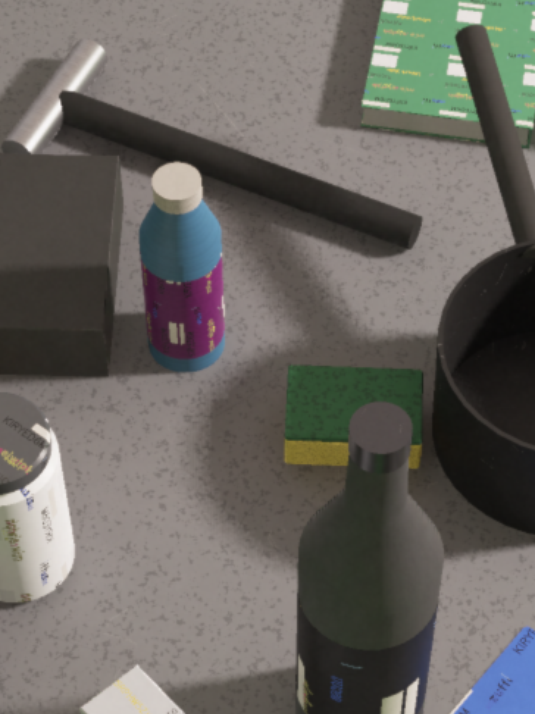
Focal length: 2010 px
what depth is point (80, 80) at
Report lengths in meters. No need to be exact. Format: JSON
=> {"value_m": 1.47}
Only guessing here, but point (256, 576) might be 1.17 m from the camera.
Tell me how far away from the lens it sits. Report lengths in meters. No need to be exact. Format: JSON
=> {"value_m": 1.25}
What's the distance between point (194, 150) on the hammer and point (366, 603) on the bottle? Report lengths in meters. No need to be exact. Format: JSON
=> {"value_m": 0.5}
